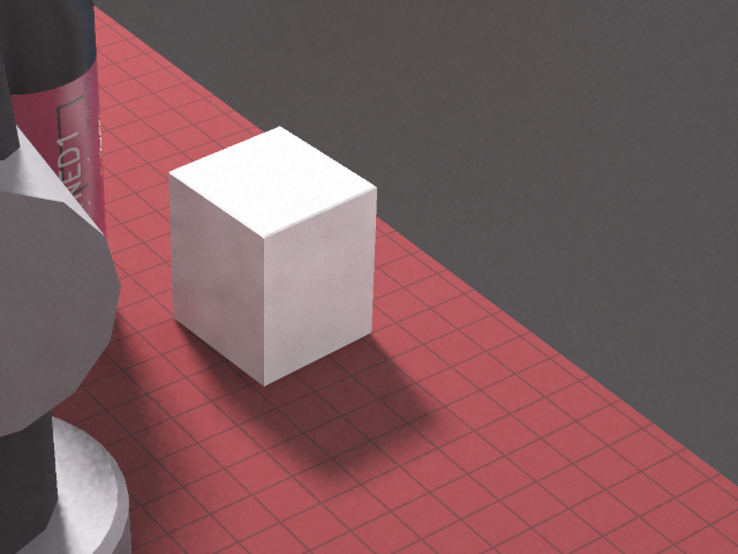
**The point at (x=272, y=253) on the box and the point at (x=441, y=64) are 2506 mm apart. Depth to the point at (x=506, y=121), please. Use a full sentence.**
The camera sees the point at (x=506, y=121) at a depth of 3219 mm.

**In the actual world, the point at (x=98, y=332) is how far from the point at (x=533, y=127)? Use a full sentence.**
A string stretched from the point at (x=98, y=332) to the point at (x=533, y=127) would measure 2525 mm.

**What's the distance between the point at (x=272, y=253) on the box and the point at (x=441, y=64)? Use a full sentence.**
Measured point to point, the point at (x=272, y=253) on the box and the point at (x=441, y=64) are 2506 mm apart.

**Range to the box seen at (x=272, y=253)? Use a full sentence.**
The z-distance from the camera to the box seen at (x=272, y=253) is 898 mm.

